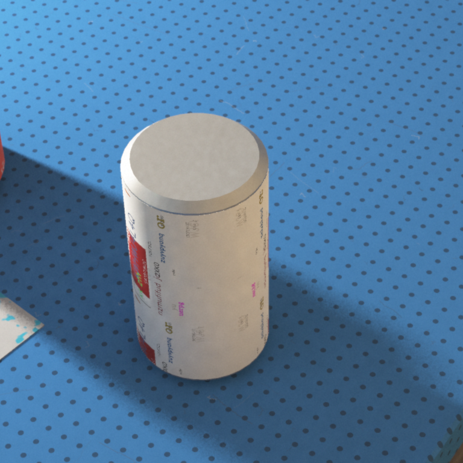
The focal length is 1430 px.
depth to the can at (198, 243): 62.9 cm
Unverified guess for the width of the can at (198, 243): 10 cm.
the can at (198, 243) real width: 6.4 cm
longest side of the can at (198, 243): 13.2 cm
